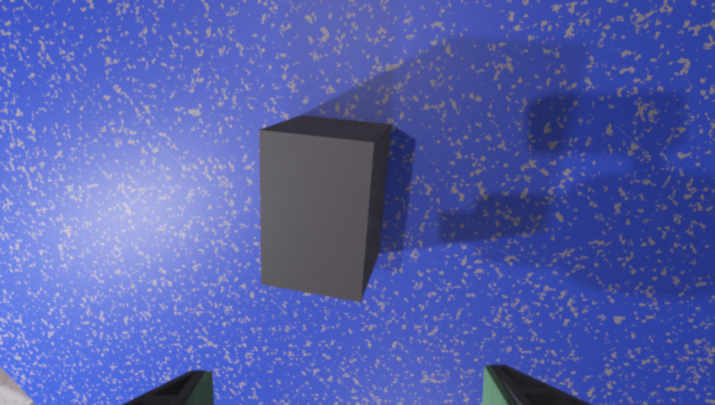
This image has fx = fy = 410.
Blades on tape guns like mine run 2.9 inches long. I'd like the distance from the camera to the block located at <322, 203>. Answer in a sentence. The range from the camera to the block located at <322, 203> is 9 inches.
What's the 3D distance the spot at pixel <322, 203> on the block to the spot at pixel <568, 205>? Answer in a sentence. The segment joining the spot at pixel <322, 203> on the block and the spot at pixel <568, 205> has a length of 6 inches.
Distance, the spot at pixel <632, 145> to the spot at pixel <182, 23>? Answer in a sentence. As the crow flies, the spot at pixel <632, 145> to the spot at pixel <182, 23> is 12 inches.
